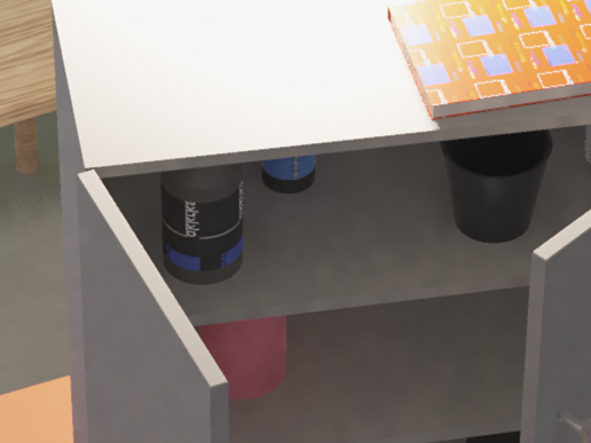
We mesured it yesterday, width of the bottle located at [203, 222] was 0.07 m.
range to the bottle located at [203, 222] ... 3.12 m
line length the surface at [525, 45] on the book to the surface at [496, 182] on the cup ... 0.13 m
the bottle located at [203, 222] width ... 0.07 m
